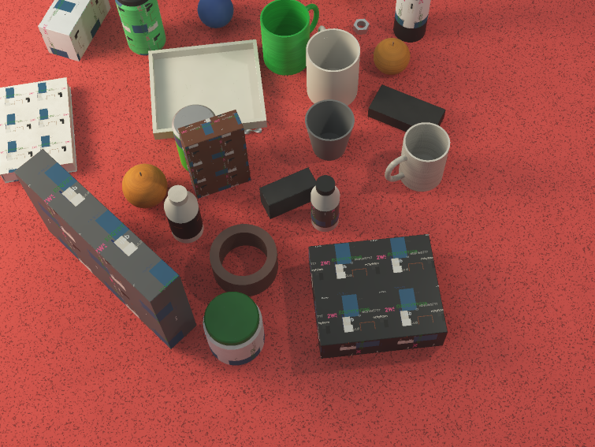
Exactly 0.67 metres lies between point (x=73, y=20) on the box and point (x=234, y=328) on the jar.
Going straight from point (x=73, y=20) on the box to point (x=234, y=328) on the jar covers 0.67 metres.
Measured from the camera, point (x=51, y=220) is 1.38 metres away.
